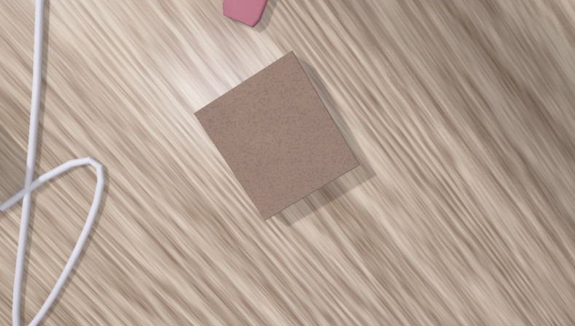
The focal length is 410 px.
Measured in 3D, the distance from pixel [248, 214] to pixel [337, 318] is 114 millimeters.
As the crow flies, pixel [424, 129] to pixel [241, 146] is 133 millimeters.
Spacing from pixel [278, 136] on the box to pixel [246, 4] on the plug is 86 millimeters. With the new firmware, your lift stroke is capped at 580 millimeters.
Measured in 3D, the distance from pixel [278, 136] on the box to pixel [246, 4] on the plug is 86 millimeters.
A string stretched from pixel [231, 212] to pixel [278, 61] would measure 114 millimeters.
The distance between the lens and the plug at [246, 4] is 257 millimeters.
